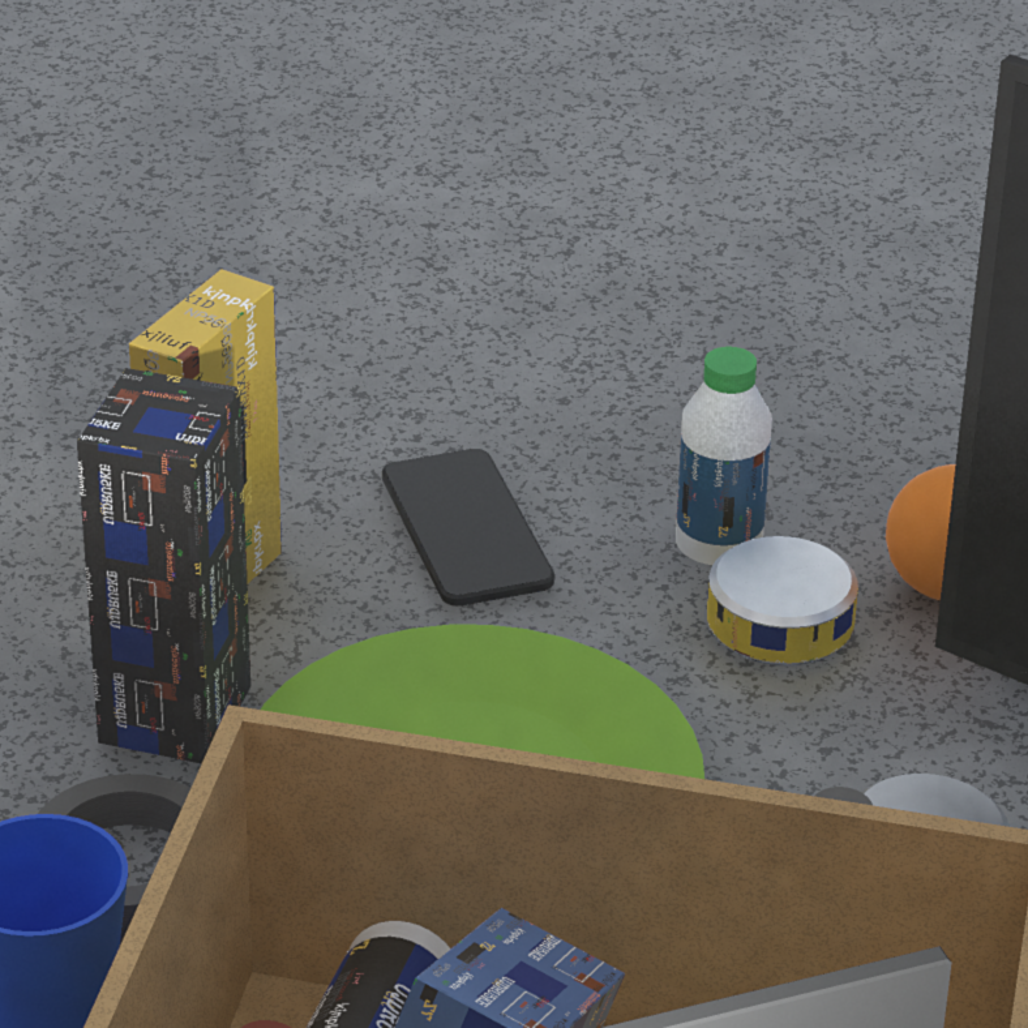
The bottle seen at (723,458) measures 0.05 m across.
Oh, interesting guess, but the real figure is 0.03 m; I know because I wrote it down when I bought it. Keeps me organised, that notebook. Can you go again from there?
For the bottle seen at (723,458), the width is 0.03 m.
